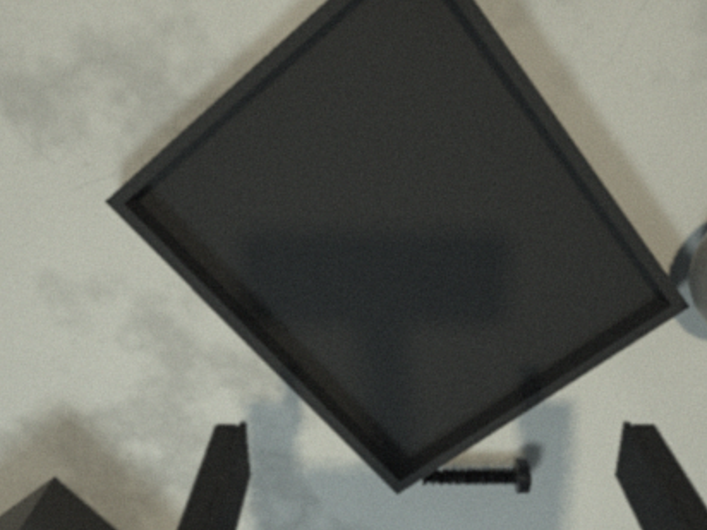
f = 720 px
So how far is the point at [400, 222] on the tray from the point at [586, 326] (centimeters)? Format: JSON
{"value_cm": 6.7}

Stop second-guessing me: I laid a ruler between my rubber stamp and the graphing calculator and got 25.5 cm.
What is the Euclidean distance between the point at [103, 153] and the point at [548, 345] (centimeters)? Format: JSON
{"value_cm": 14.4}

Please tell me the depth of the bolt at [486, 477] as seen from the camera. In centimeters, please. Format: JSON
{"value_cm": 23.6}

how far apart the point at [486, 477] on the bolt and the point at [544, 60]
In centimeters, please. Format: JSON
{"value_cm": 13.2}

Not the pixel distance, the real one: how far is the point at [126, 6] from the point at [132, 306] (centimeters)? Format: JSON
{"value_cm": 8.7}

